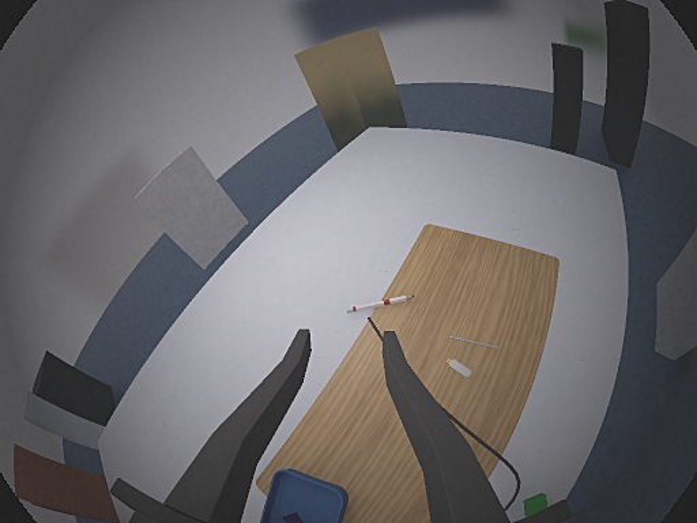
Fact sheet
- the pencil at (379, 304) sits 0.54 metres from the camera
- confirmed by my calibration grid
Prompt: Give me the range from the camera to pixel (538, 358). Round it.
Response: The depth is 0.35 metres.

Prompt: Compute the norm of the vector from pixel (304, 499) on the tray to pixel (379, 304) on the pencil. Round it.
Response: Straight line: 0.44 metres.

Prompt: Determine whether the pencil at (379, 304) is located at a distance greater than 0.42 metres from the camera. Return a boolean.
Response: True

